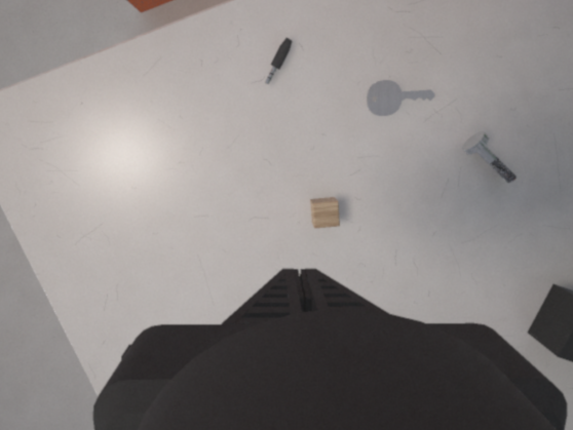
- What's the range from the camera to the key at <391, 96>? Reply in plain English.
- Close to 28.3 cm.
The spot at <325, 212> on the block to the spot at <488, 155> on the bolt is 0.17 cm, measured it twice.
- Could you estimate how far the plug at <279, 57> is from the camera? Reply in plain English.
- Roughly 26.9 cm from the viewpoint.
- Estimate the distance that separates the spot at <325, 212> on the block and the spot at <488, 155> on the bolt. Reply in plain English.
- Roughly 13.2 cm. The 0.17 cm figure must have the wrong number or unit.
